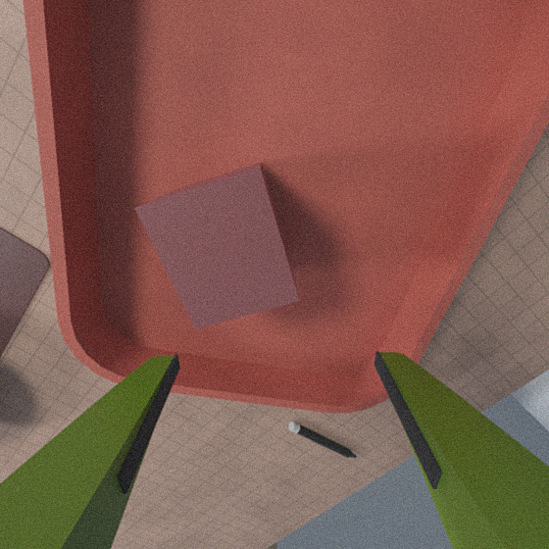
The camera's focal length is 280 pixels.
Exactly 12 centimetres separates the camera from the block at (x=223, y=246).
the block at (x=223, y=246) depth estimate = 12 centimetres
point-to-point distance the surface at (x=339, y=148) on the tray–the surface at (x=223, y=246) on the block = 10.2 centimetres
